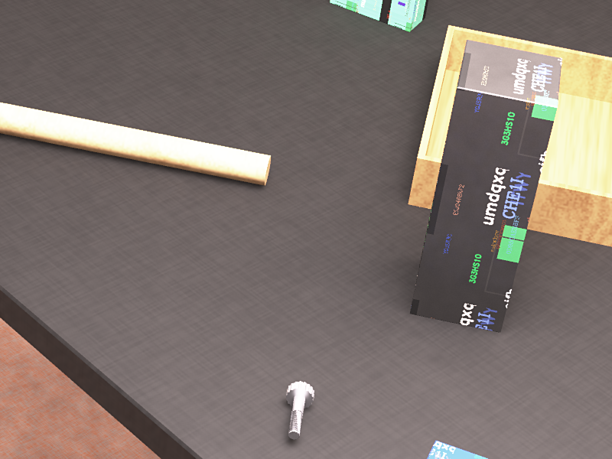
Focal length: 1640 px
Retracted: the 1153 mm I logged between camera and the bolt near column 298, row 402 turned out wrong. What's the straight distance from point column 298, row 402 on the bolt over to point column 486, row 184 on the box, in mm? 203
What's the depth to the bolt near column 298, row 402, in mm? 1121
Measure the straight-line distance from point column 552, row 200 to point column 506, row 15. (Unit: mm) 371
